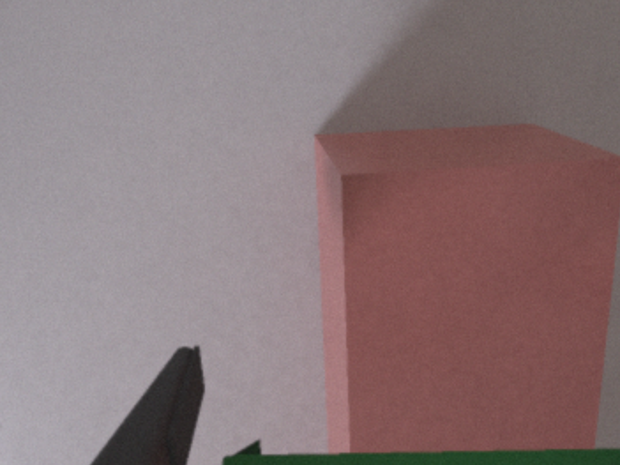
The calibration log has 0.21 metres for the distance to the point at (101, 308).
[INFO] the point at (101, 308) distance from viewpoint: 0.21 metres
